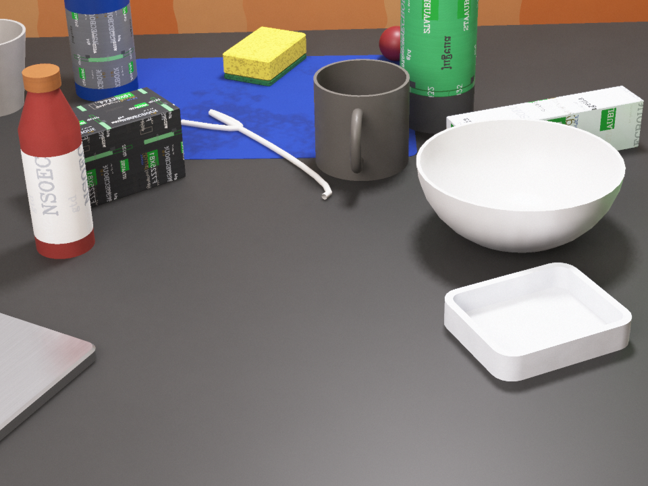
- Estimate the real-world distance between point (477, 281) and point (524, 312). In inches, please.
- 2.4in
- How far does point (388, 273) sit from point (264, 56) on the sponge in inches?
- 16.7in
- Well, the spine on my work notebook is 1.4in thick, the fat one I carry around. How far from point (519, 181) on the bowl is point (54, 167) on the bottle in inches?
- 16.3in
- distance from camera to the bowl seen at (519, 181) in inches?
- 45in
